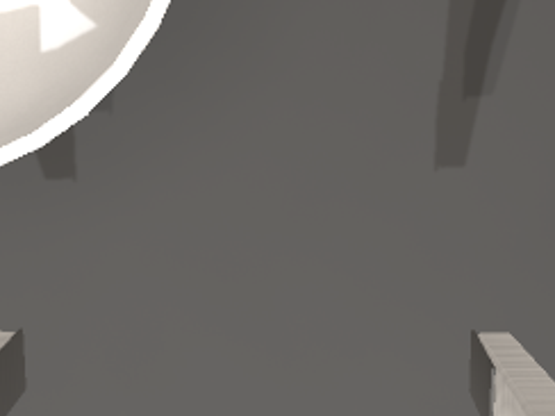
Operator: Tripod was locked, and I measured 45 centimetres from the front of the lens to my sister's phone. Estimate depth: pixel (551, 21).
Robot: 18.2 centimetres
